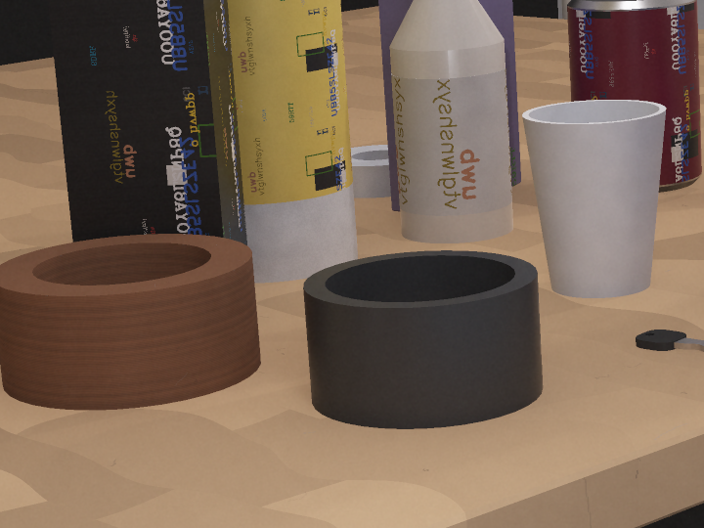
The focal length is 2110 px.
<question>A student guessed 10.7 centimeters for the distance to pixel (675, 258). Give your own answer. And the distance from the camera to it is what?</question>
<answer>roughly 104.4 centimeters</answer>
